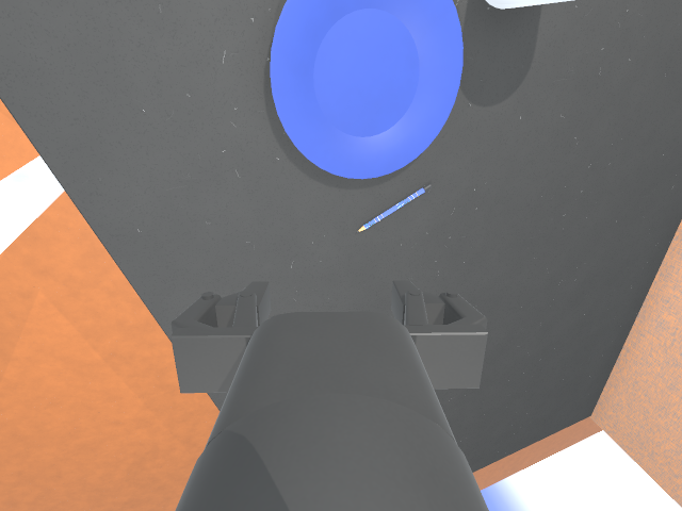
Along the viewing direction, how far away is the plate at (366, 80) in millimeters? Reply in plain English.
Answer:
Maybe 357 millimetres.
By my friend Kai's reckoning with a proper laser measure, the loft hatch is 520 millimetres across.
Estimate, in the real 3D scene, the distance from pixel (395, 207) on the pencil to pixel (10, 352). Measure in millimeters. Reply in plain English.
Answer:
1641 millimetres or so.
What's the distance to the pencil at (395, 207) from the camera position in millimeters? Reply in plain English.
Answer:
448 millimetres or so.
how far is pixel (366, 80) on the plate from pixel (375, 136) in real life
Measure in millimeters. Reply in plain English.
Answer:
The distance is about 60 millimetres.
